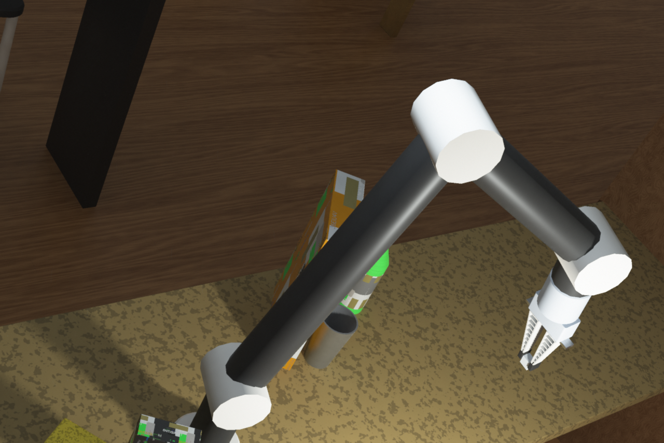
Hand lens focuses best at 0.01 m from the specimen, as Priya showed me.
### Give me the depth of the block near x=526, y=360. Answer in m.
1.76 m.

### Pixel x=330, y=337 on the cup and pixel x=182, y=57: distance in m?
1.99 m.

